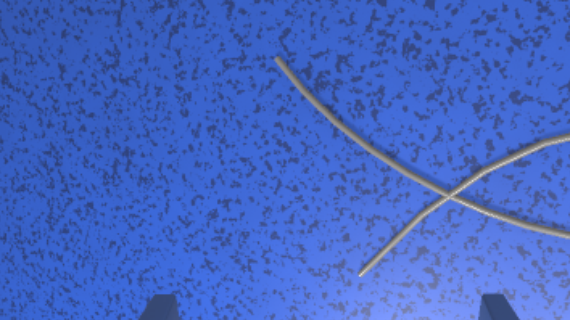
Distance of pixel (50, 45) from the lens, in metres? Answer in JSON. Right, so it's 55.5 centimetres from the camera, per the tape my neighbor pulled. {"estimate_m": 0.555}
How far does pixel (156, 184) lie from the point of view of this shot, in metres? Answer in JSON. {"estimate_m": 0.531}
